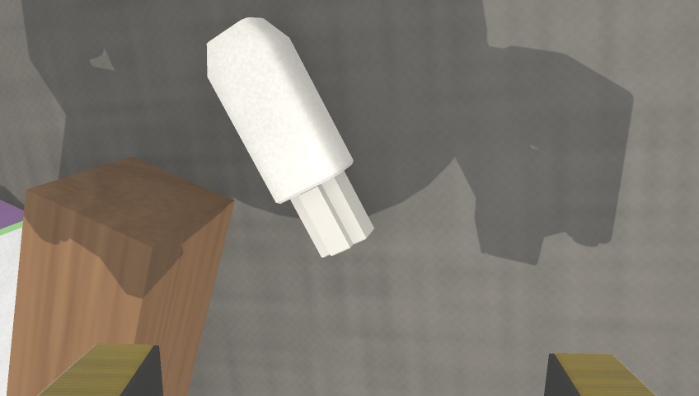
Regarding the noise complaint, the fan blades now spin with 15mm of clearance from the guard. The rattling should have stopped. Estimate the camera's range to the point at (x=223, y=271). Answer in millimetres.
145
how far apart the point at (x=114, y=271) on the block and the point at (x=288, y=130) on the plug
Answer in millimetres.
45
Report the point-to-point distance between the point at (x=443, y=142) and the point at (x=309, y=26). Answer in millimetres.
38
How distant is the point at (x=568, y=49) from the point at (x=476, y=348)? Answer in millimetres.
68
